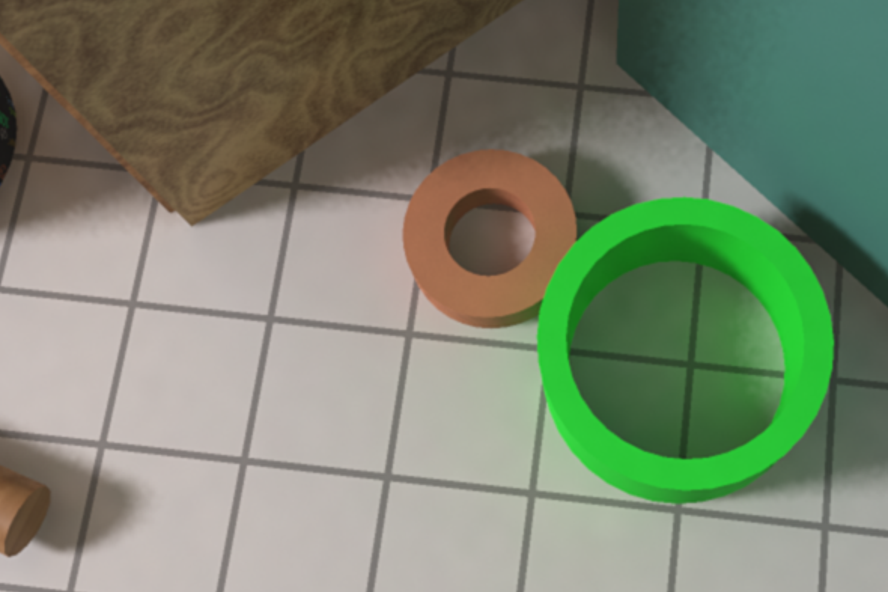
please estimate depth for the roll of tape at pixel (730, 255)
It's roughly 478 mm from the lens.
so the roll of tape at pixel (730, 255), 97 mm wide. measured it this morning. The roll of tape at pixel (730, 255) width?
The answer is 97 mm.
